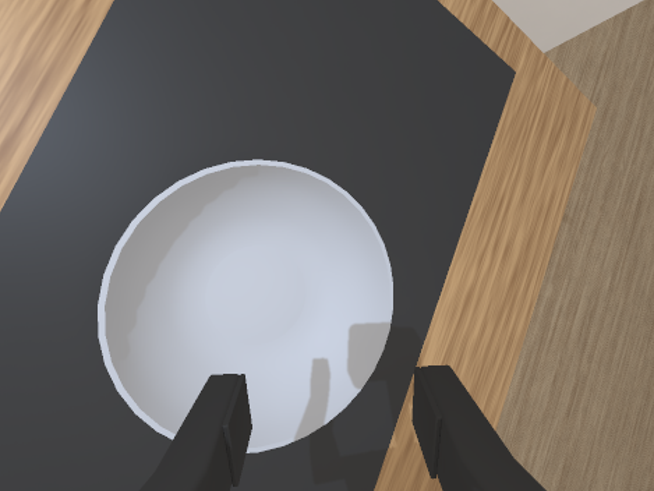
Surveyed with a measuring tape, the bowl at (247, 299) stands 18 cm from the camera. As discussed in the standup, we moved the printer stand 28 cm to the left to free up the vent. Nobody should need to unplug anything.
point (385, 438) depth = 22 cm
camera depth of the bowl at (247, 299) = 18 cm
